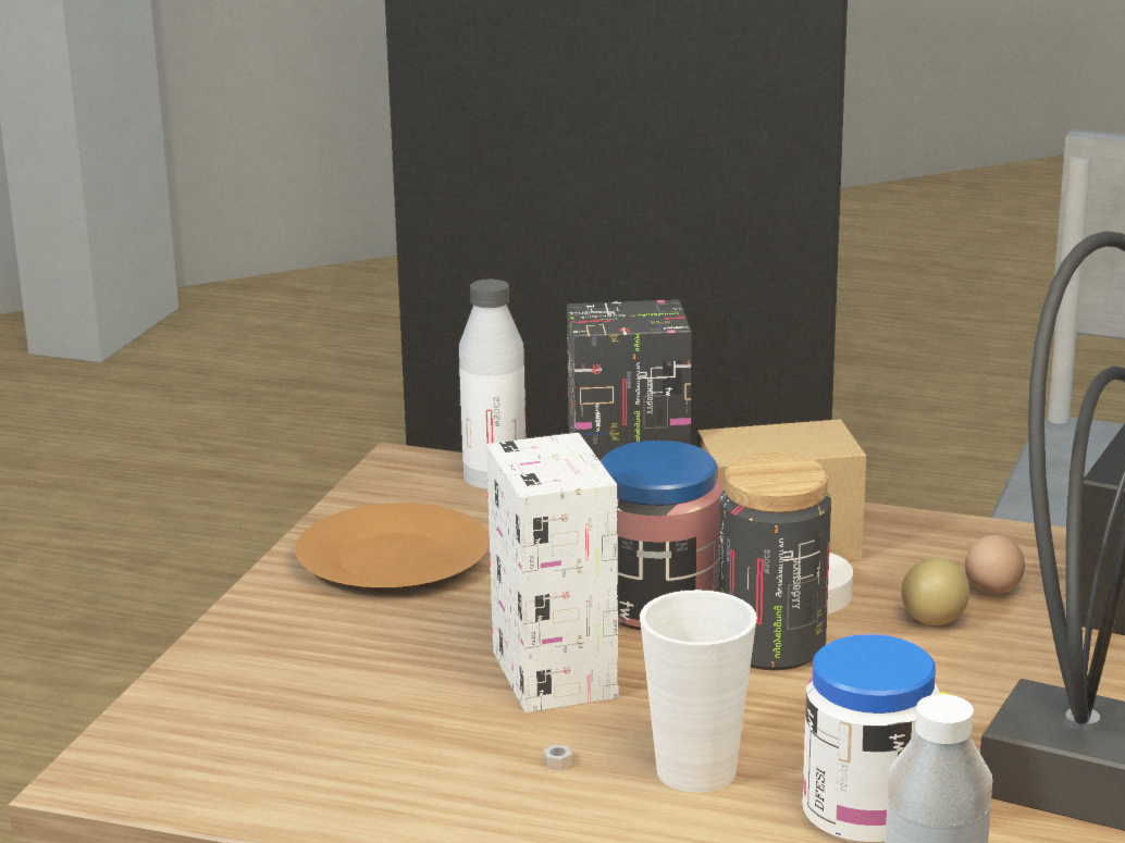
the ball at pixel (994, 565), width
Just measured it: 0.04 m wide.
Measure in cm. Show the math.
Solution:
Real size ~ 4.0 cm, as given
Answer: 4.0 cm
